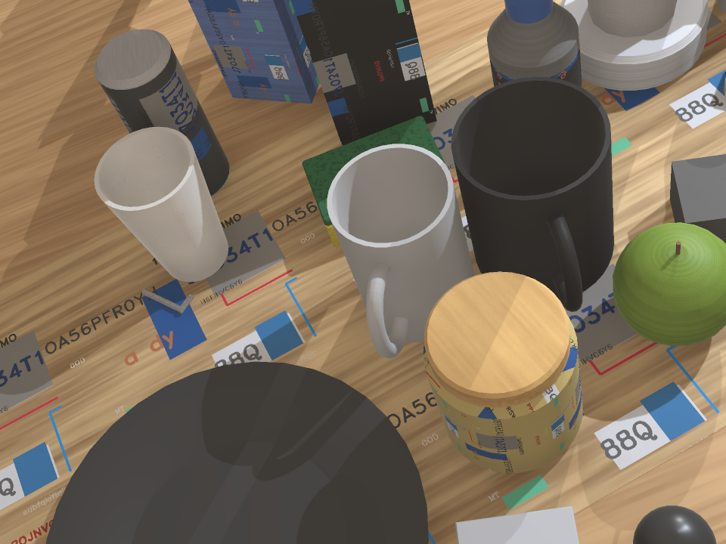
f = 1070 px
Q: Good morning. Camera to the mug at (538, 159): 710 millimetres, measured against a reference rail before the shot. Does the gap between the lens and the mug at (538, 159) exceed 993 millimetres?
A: no
